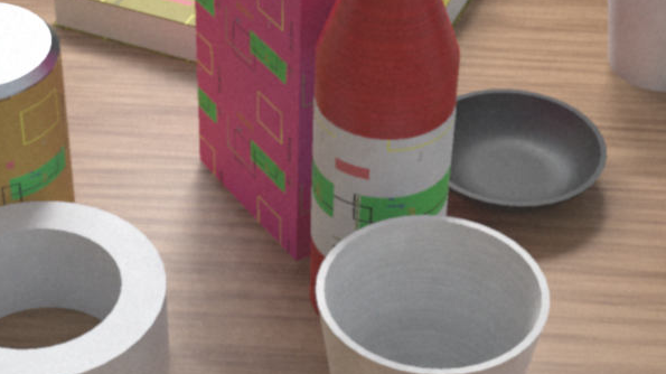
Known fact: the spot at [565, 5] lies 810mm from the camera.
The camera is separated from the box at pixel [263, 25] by 620mm.
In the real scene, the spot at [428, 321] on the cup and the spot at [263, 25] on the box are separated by 122mm, point to point.
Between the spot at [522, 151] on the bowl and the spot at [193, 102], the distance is 143mm.
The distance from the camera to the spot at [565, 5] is 810mm.
